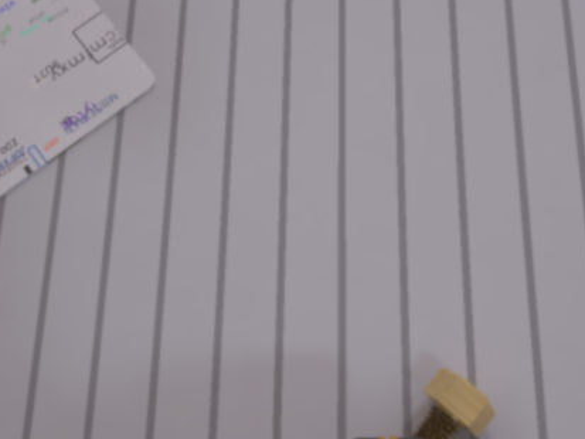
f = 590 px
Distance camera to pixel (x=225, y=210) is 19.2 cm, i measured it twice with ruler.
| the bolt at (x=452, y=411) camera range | 15 cm |
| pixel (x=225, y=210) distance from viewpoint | 19.2 cm |
